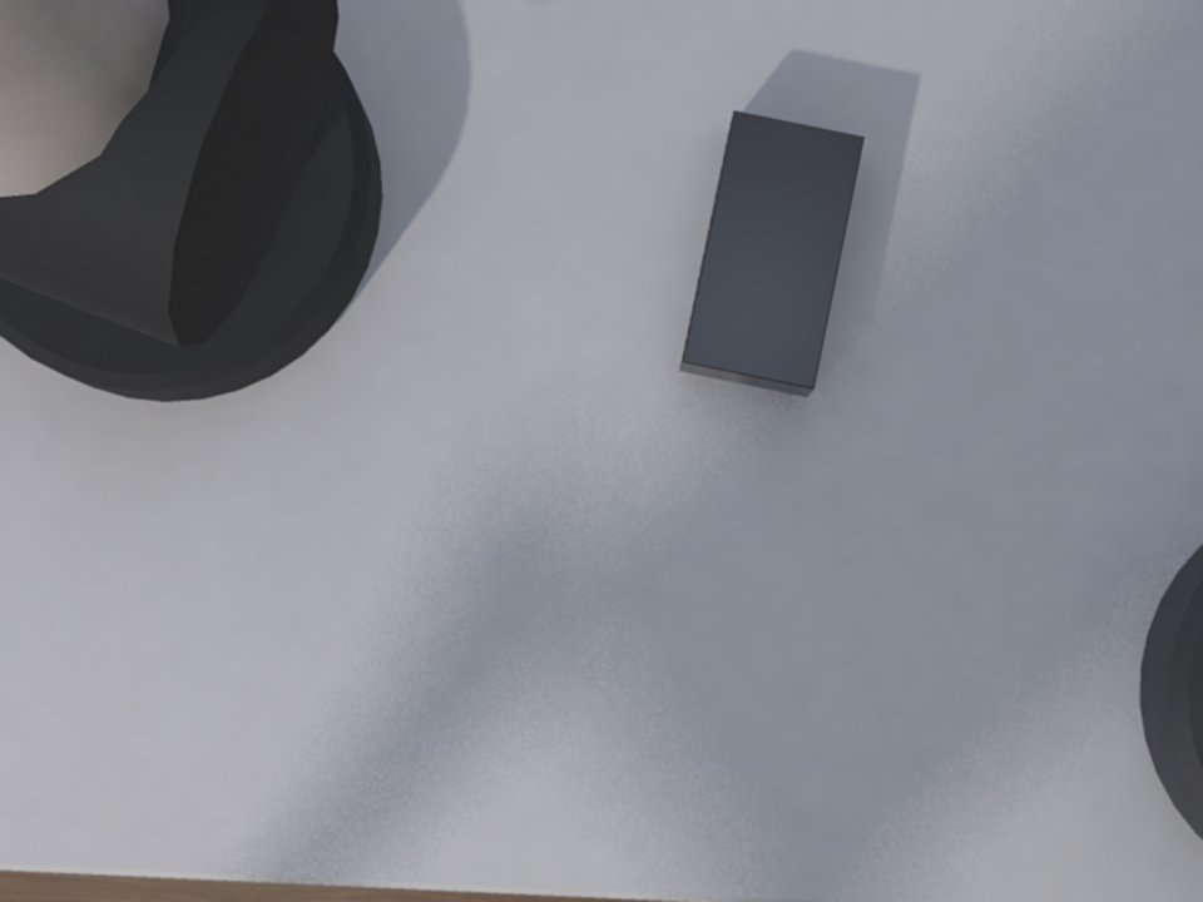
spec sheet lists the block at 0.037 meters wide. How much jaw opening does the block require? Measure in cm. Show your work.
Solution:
True size ≈ 3.7 cm (from the question)
So the width is 3.7 cm.
